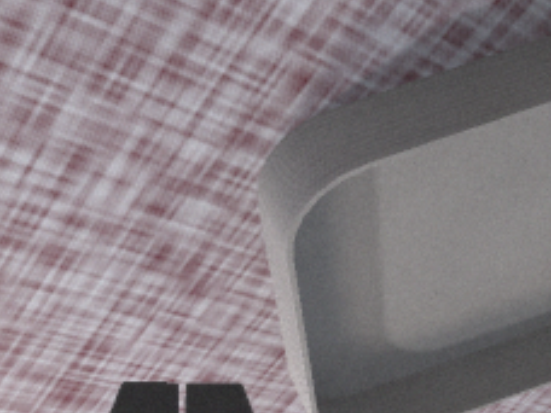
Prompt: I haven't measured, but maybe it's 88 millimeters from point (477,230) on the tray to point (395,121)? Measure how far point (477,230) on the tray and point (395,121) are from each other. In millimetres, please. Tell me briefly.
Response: The direct distance between point (477,230) on the tray and point (395,121) works out to 82 millimeters.

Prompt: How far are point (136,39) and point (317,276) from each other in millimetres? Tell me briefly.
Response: Taking depth into account, point (136,39) and point (317,276) are 120 millimeters apart.

